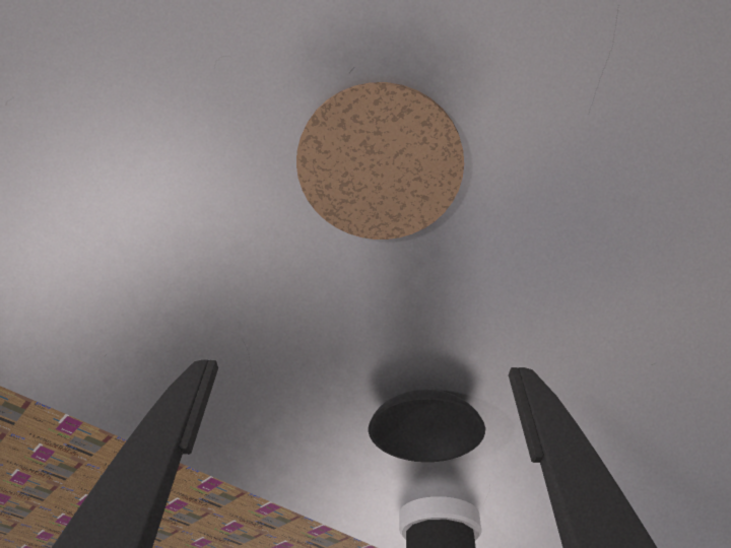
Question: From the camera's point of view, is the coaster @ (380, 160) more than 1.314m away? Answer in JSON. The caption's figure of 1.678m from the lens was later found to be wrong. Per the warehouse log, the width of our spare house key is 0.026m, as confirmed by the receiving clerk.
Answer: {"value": false}

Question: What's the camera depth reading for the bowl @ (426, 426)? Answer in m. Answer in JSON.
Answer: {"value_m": 0.399}

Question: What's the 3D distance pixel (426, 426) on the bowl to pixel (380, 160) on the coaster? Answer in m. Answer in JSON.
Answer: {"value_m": 0.253}

